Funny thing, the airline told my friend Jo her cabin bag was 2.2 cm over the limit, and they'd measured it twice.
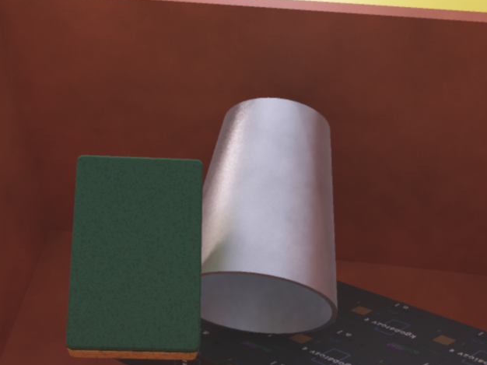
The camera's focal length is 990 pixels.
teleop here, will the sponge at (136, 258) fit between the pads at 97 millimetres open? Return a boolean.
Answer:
True
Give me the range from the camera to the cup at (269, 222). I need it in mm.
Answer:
Roughly 504 millimetres.
